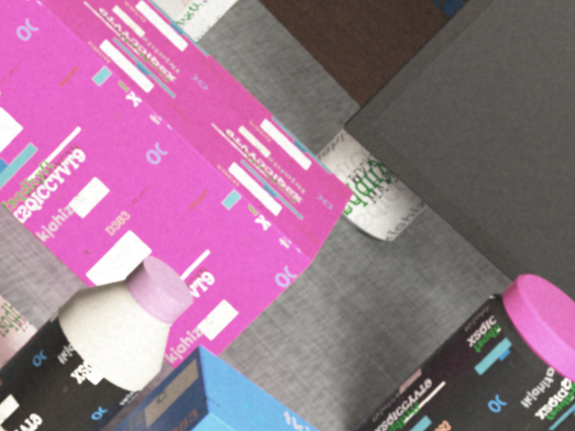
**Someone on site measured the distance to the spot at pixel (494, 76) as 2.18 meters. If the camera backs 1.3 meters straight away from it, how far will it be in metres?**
3.48

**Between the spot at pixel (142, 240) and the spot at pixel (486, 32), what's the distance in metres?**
0.25

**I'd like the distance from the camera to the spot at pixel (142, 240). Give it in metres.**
2

